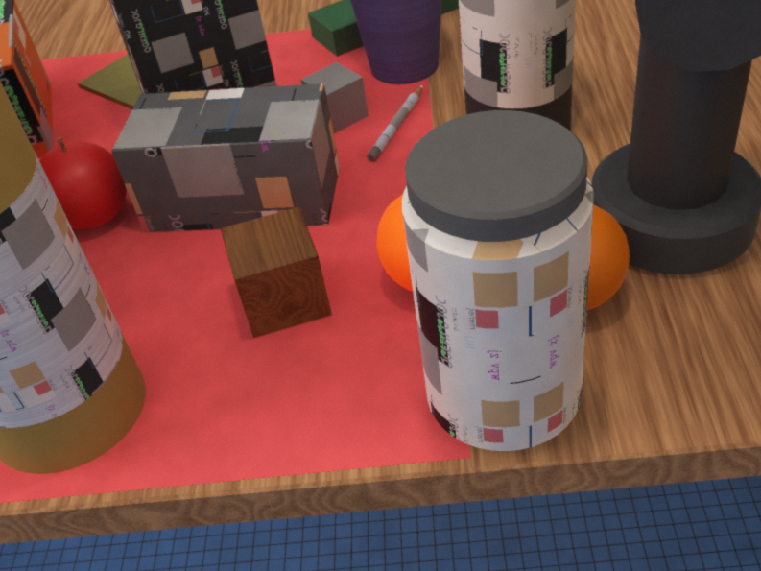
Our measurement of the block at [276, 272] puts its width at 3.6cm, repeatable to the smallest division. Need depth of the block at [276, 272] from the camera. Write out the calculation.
Actual span ≈ 3.6 cm (from the question)
Edge pixels: (235, 283), (319, 259)
Span in pixels = √((319 - 235)² + (283 - 259)²) = 87 px
Focal length ≈ 880 px
Depth = focal length · actual span / span in pixels = 880 · 3.6 / 87 = 36.4 cm
